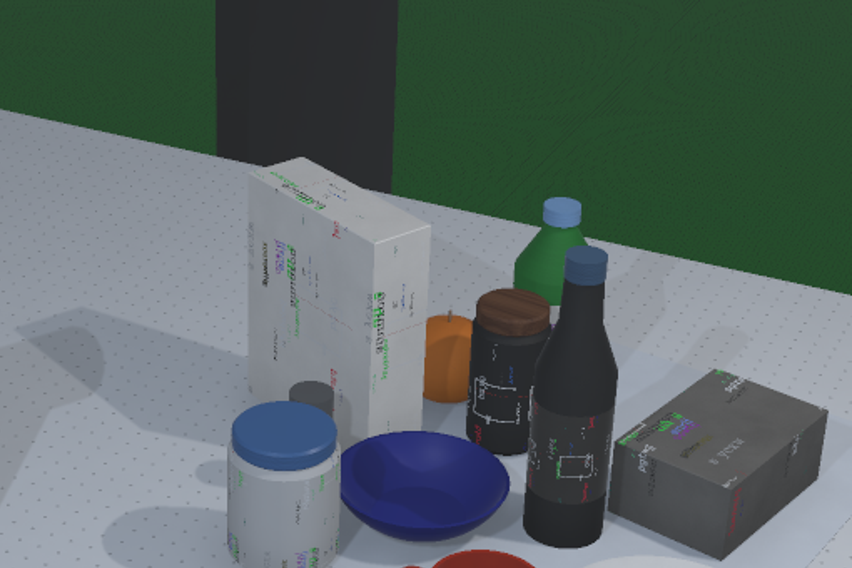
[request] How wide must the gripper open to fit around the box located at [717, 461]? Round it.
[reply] 14 centimetres.
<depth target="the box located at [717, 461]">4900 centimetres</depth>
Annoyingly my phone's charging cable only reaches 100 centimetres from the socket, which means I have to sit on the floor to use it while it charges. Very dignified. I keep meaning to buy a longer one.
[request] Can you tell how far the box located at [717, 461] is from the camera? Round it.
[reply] I think there's been a mix-up: it looks like 145 centimetres, not 4900 centimetres.
